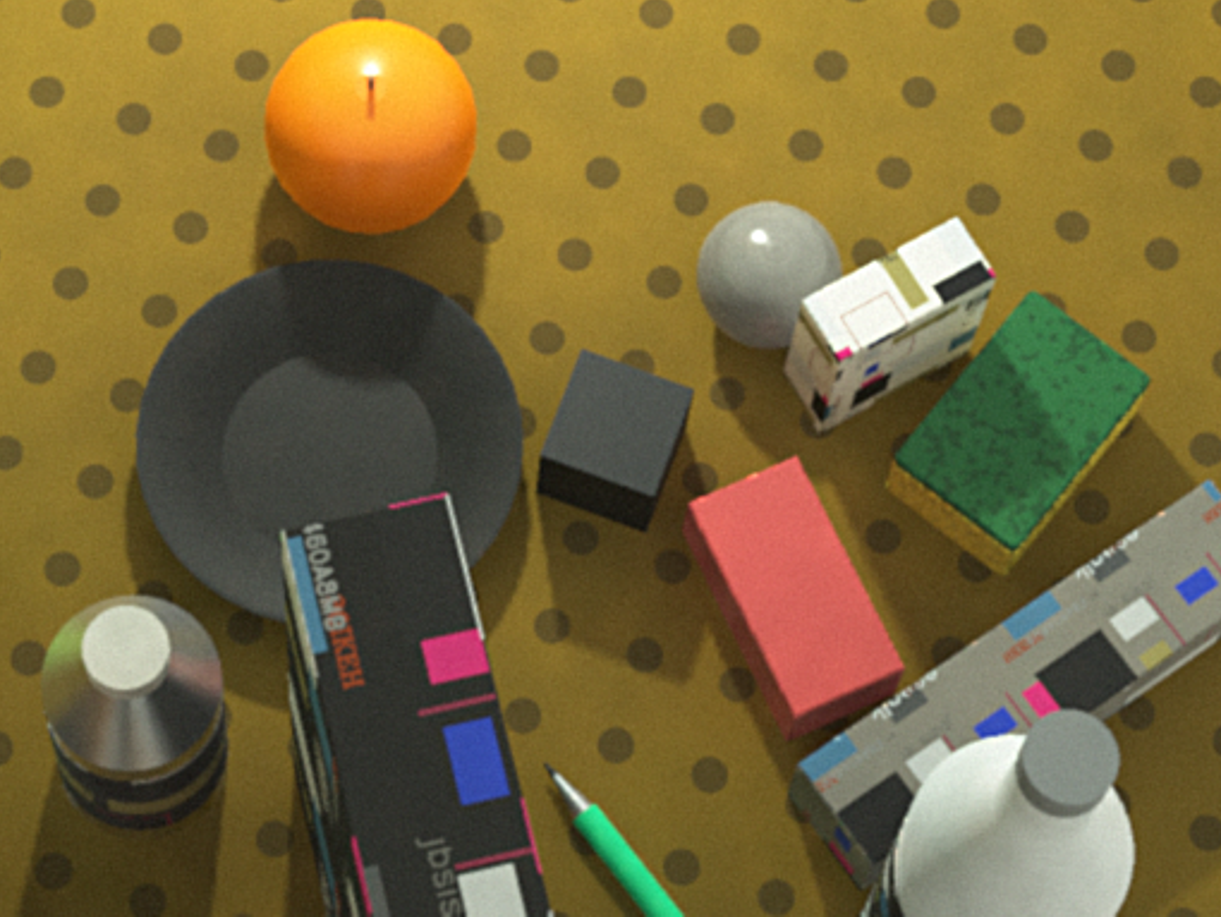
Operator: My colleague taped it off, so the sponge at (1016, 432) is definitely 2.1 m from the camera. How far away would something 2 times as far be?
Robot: 4.2 m
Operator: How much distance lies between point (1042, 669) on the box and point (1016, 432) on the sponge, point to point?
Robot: 0.12 m
